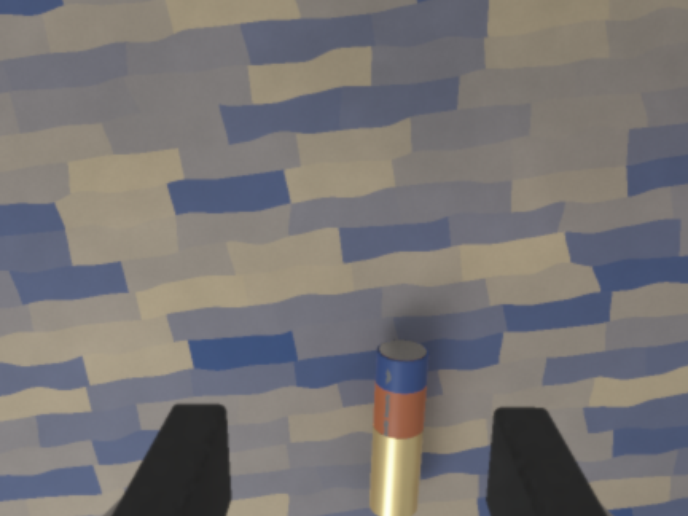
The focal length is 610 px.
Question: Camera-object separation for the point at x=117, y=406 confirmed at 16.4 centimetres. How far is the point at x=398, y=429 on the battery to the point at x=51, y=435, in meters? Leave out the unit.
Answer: 0.095

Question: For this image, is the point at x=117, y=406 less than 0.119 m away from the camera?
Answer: No.

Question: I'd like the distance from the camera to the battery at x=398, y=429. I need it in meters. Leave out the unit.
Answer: 0.151

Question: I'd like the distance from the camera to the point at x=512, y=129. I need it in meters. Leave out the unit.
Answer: 0.143

